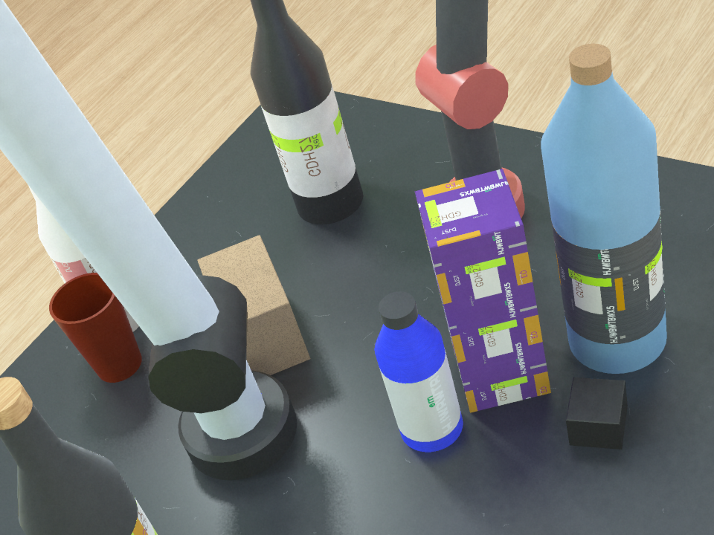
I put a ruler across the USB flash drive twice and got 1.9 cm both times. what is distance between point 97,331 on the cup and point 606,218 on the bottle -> about 49.3 cm
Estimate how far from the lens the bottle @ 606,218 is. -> about 89.1 cm
